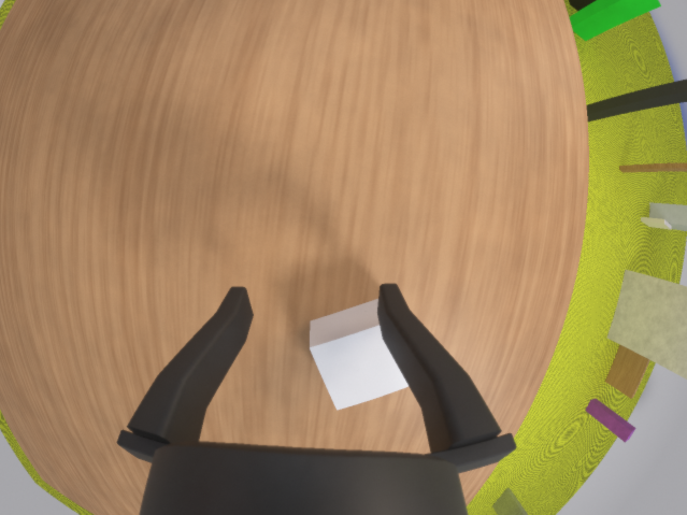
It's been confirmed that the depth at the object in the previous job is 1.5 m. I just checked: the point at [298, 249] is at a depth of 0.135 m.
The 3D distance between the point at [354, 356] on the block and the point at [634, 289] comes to 2.071 m.
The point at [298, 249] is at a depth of 0.135 m.
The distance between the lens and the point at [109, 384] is 0.136 m.
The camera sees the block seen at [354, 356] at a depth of 0.115 m.
